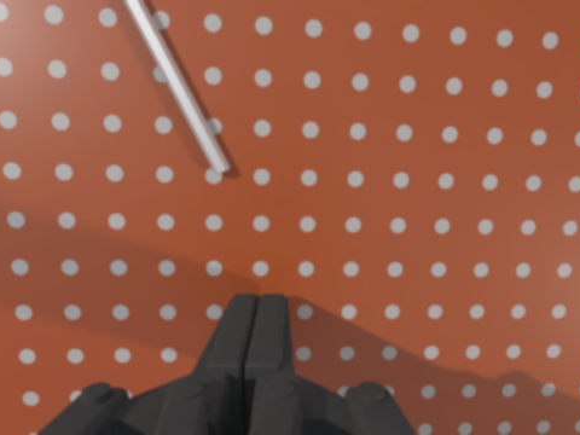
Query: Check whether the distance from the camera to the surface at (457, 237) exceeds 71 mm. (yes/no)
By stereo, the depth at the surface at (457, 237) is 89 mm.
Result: Yes
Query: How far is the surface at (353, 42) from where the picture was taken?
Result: Depth: 82 mm.
